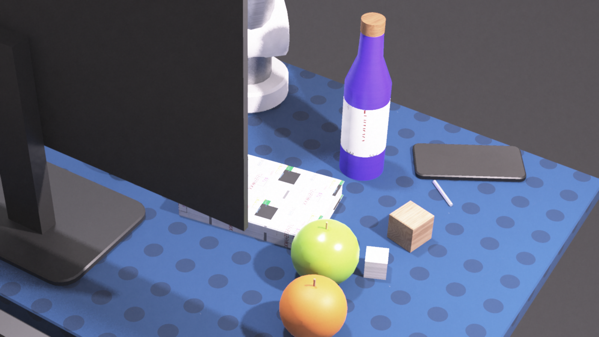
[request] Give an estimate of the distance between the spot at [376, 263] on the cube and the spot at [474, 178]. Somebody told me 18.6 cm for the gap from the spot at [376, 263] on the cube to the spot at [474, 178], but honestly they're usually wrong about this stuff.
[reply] ~23.8 cm
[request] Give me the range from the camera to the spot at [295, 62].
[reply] ~292.7 cm
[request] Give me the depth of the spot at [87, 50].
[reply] ~113.4 cm
